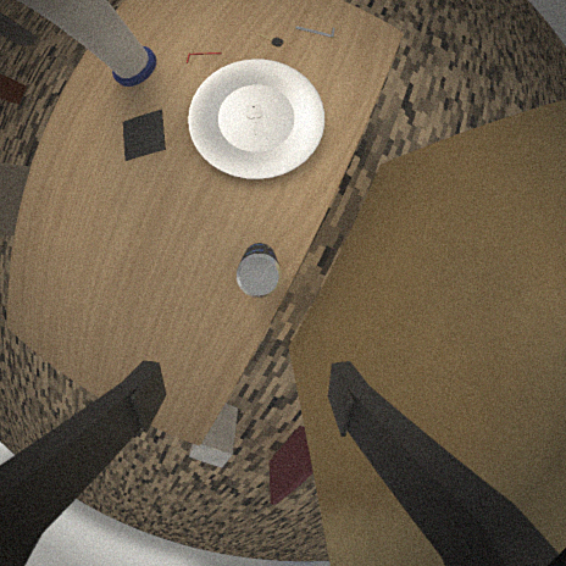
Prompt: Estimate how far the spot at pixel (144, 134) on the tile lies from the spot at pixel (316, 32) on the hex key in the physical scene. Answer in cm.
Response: 38 centimeters

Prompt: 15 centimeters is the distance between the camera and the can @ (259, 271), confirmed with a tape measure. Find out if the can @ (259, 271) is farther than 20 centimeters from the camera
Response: no

